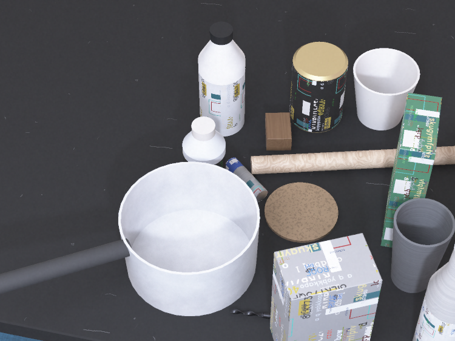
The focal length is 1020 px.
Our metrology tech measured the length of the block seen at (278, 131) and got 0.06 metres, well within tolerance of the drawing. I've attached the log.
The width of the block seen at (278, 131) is 0.04 metres.
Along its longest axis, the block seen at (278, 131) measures 0.06 metres.
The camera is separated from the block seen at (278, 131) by 1.58 metres.
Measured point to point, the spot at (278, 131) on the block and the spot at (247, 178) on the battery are 0.1 metres apart.
